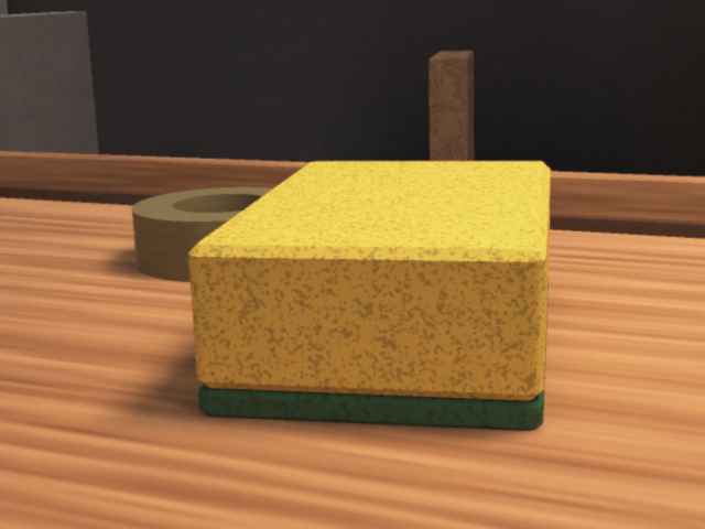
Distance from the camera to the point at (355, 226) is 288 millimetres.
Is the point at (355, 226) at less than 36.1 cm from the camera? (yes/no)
Yes
